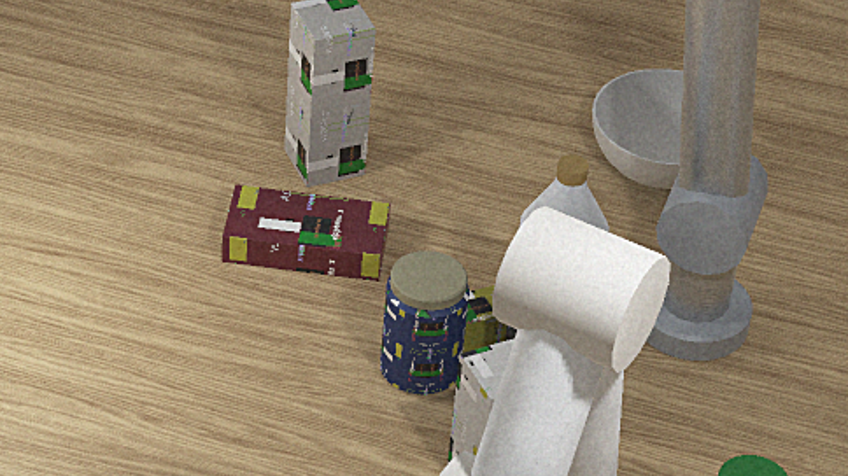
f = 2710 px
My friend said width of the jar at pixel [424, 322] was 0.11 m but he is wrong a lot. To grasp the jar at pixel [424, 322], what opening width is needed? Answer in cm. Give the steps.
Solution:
Distance from the camera ~ 277.8 cm
Opposite edges: (383, 318), (465, 325)
Apparent size = sqrt((465 - 383)**2 + (325 - 318)**2) = 82 px
True size = distance from the camera * apparent size / focal length = 277.8 * 82 / 2710 = 8.4 cm
